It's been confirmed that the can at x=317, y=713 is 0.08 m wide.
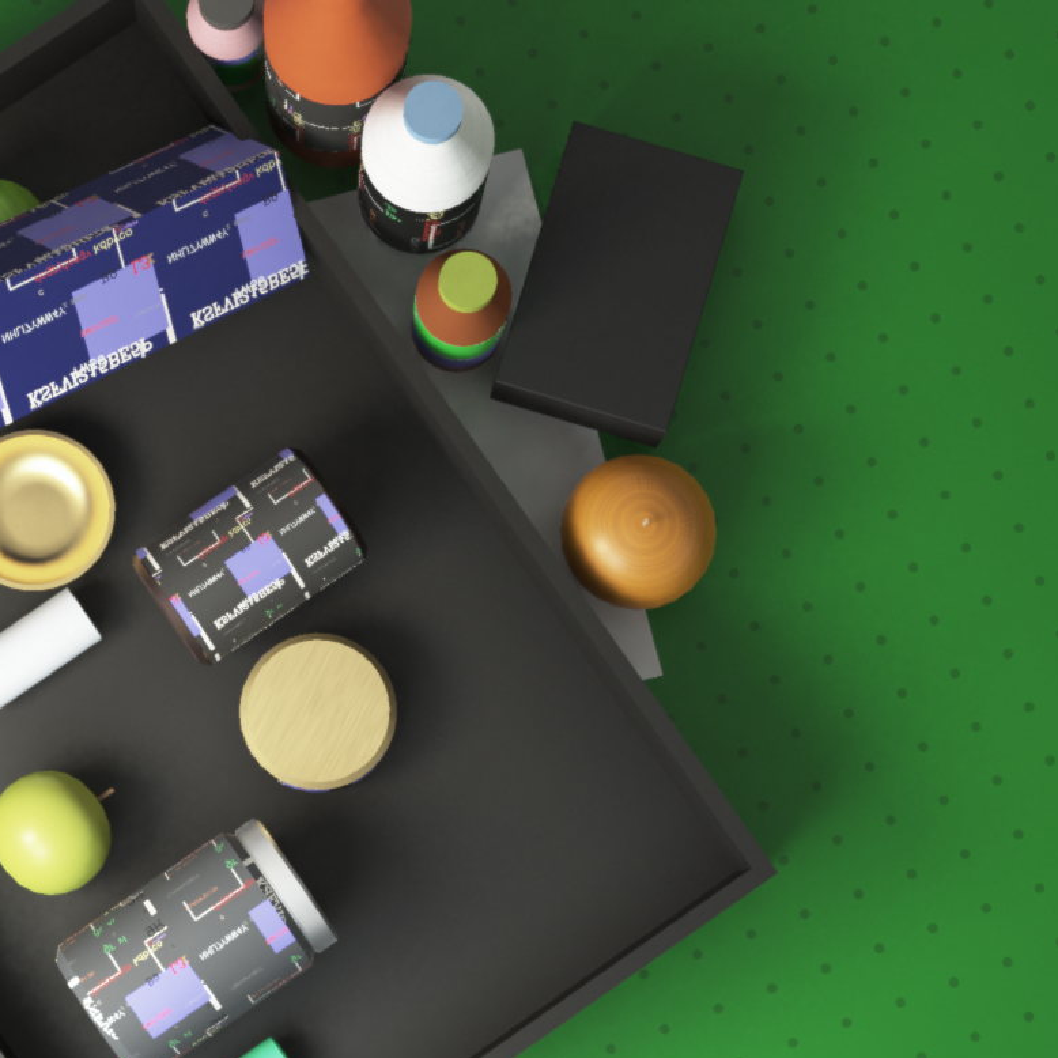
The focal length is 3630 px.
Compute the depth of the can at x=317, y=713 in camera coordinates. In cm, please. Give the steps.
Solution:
Actual span ≈ 8.0 cm, as given
Edges: (240, 713), (396, 713)
Span in the image = 396 − 240 = 156 px
Depth = focal length × actual span / span in the image = 3630 × 8.0 / 156 = 186.2 cm
